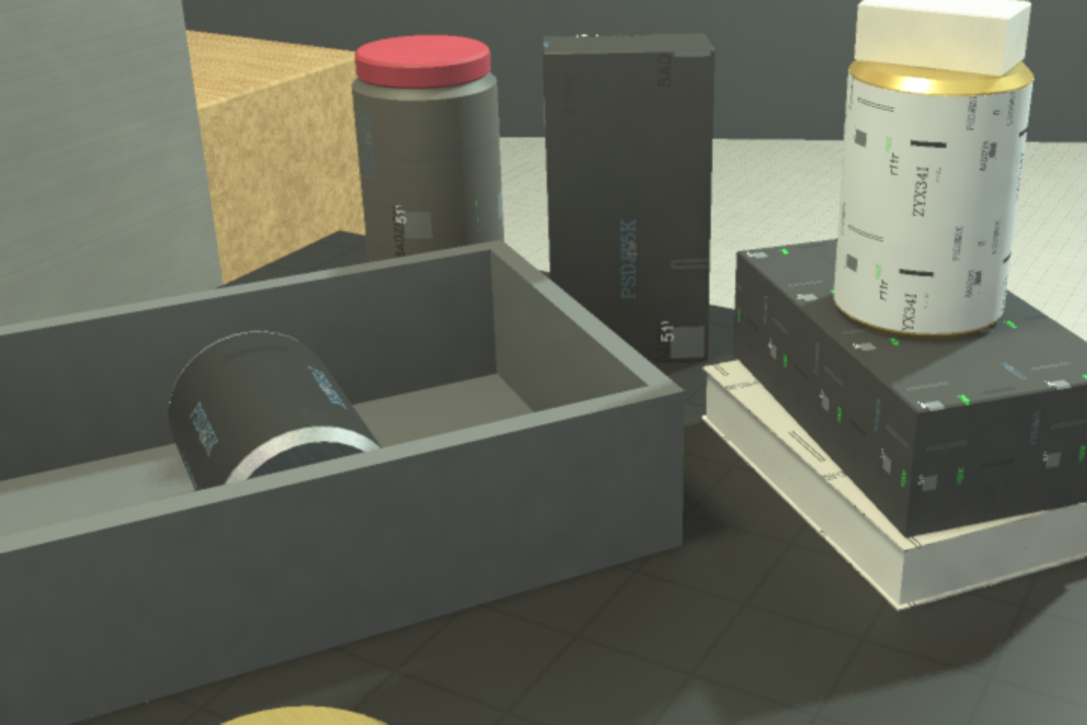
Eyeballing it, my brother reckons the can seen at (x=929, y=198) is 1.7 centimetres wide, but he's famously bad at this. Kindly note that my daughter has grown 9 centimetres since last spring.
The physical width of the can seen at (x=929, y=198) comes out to 7.1 centimetres.
